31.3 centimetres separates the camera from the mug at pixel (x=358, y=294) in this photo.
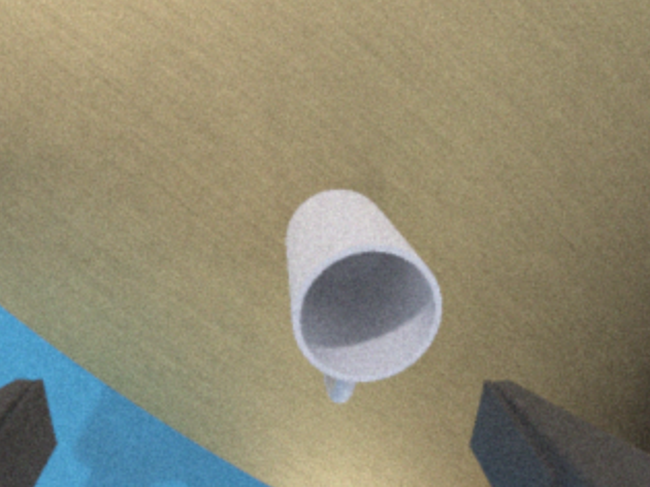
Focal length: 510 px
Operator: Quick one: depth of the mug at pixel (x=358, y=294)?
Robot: 31.3 centimetres
